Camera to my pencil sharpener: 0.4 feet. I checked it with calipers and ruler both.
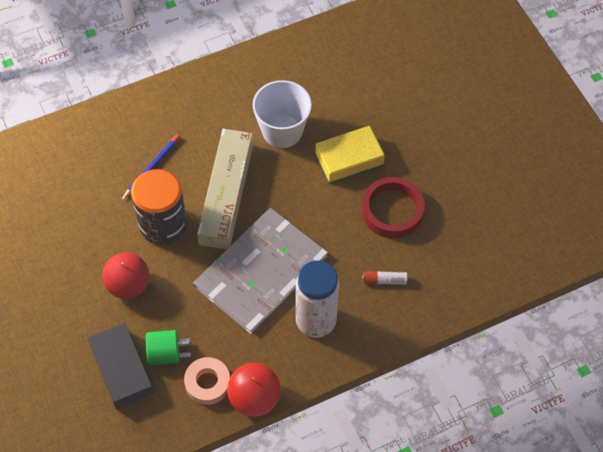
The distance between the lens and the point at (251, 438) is 8.5 feet.
